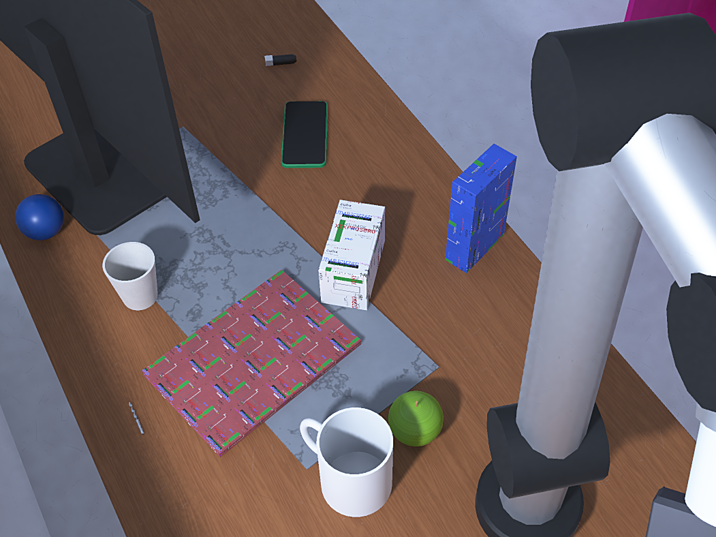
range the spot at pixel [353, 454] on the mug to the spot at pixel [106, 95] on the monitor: 561 millimeters
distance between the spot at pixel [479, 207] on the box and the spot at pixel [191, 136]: 522 millimeters
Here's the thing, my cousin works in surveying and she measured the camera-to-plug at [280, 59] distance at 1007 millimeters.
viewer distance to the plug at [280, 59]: 1007 millimeters
